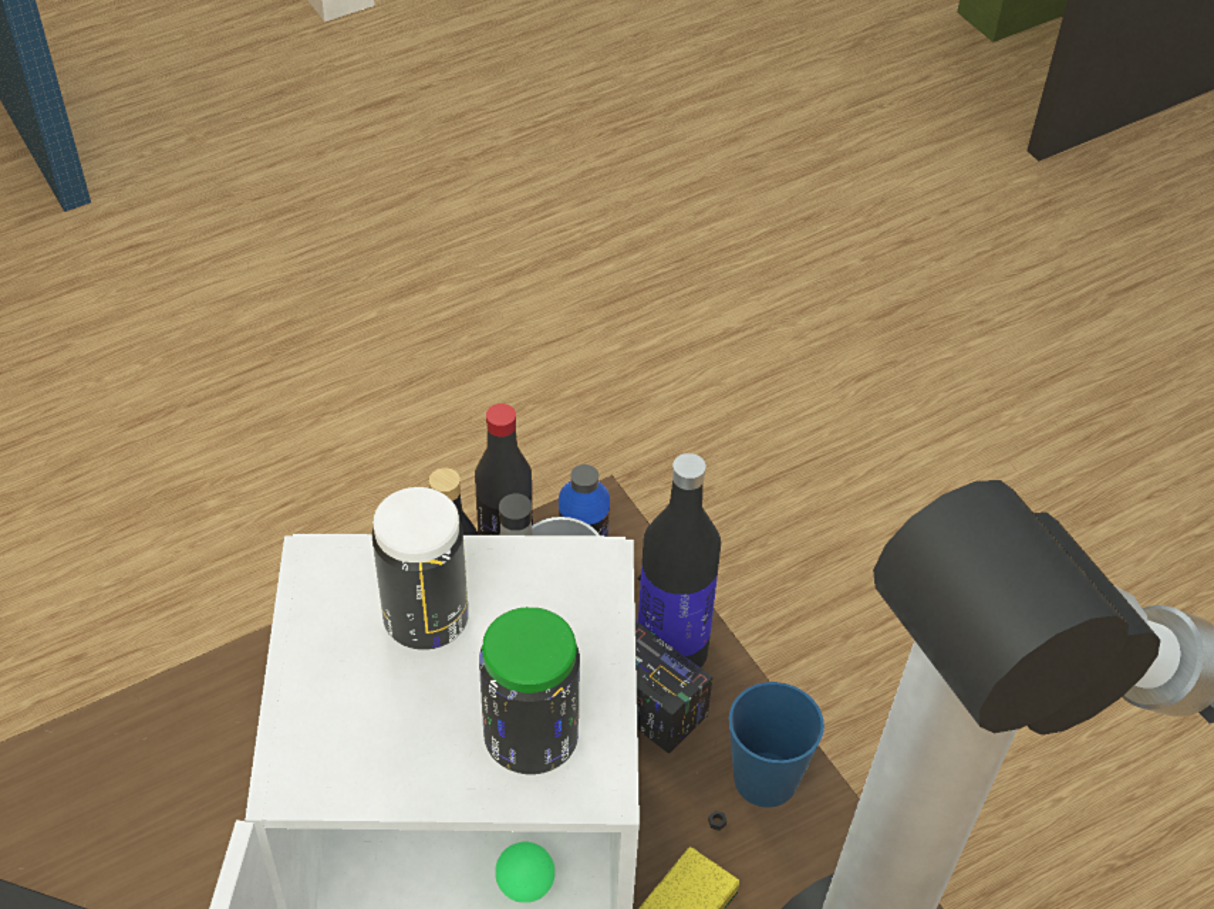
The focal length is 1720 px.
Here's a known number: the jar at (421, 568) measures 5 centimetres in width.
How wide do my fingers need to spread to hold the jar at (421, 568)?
5 centimetres
